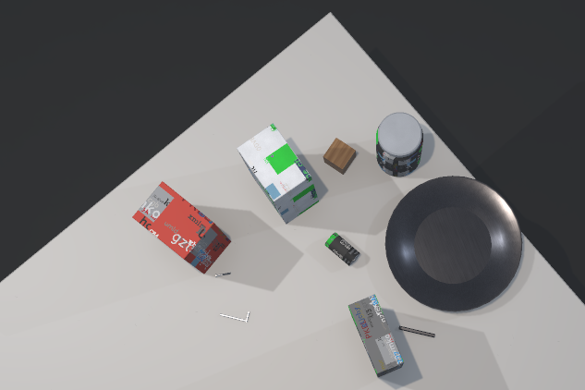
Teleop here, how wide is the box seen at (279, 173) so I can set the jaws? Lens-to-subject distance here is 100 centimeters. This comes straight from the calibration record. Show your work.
Depth = 100.0 cm (given)
Opposite edges: (260, 187), (298, 160)
Span in pixels = √((298 − 260)² + (187 − 160)²) = 47 px
Focal length ≈ 990 px
True span = depth × span in pixels ÷ focal length = 100.0 × 47 ÷ 990 = 4.7 cm
